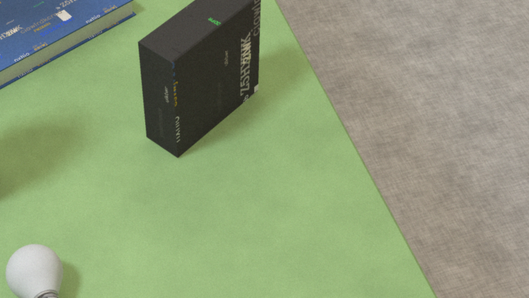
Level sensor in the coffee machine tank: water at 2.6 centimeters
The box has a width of 9 centimeters.
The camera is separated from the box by 56 centimeters.
